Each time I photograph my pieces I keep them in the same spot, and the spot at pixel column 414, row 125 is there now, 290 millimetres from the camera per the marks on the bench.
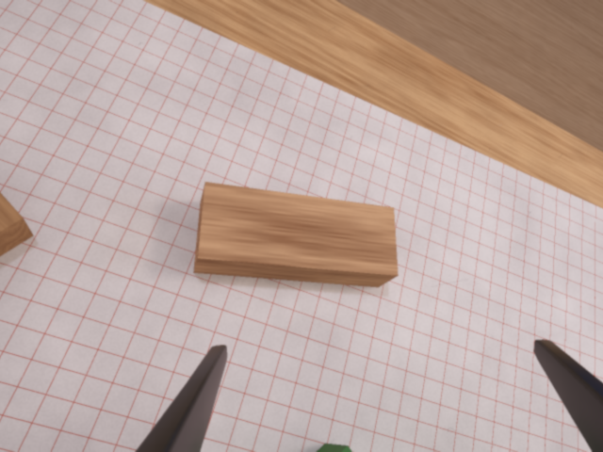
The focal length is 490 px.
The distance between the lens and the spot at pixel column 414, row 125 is 290 millimetres.
